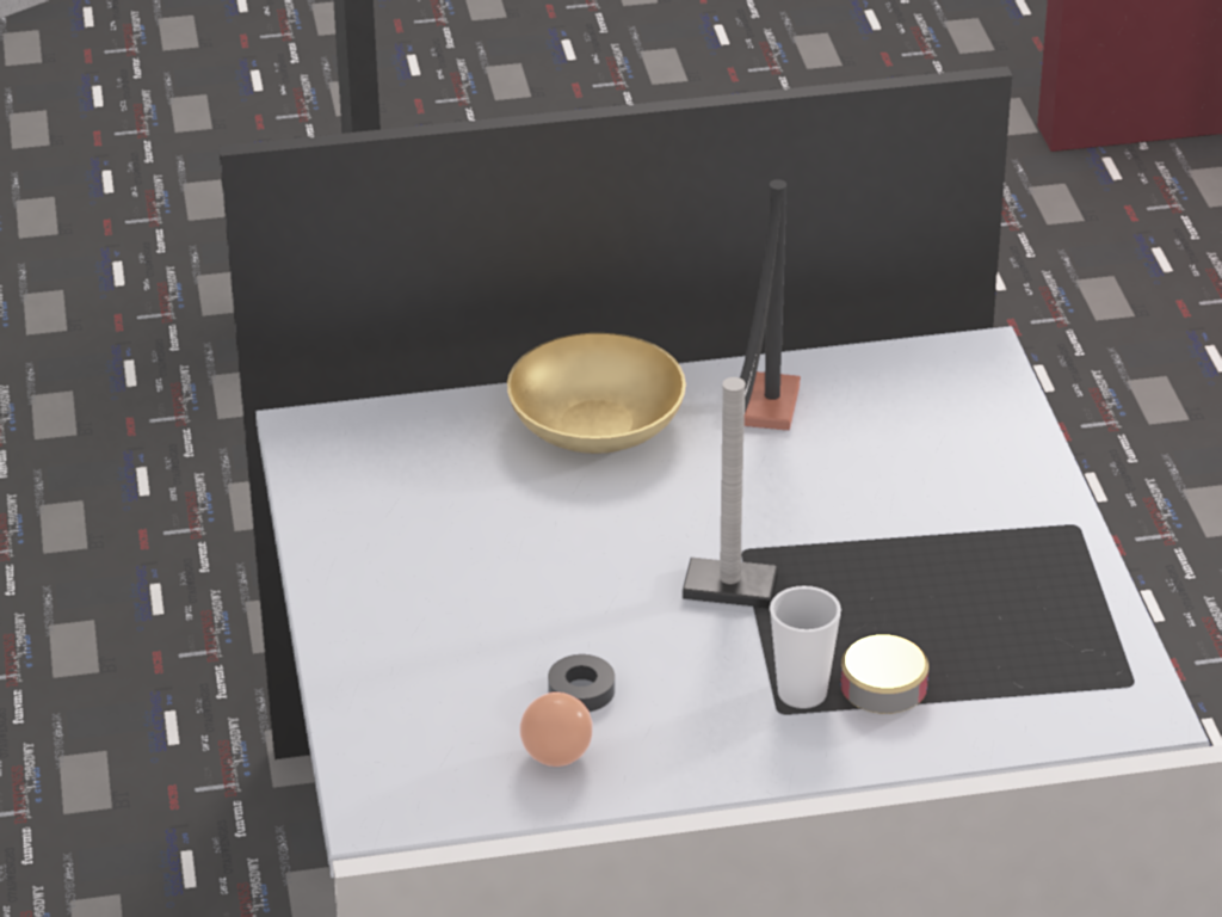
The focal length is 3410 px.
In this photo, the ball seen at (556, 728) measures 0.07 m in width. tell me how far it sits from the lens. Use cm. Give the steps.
Actual size = 7.0 cm (as stated)
Endpoints: (520, 729), (592, 729)
Size in the image = 592 − 520 = 72 px
Depth = focal length × actual size ÷ size in the image = 3410 × 7.0 ÷ 72 = 331.5 cm
